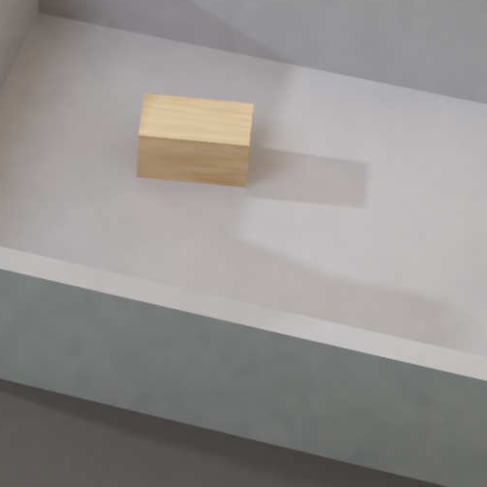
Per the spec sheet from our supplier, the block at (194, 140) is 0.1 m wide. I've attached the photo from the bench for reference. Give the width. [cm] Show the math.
Real size = 10.0 cm (from the question)
Answer: 10.0 cm
